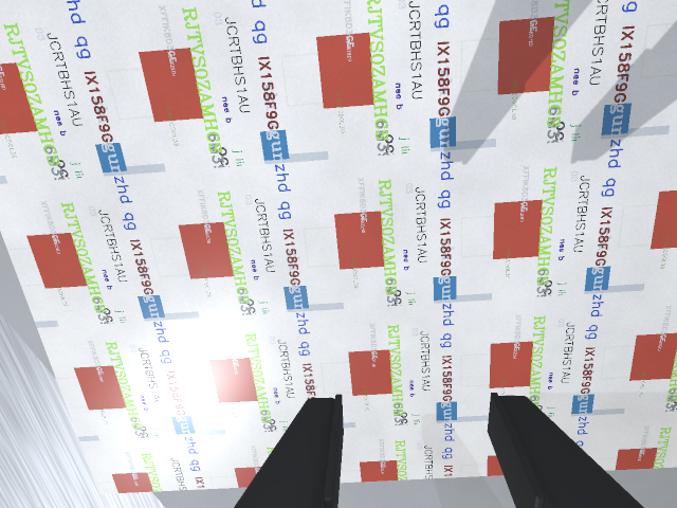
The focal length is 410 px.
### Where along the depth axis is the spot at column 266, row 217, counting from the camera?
15.3 cm

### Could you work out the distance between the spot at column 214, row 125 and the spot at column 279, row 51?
3.3 cm

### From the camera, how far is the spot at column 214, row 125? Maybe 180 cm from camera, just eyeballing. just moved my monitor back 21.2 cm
14.4 cm

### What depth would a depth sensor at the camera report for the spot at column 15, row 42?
14 cm

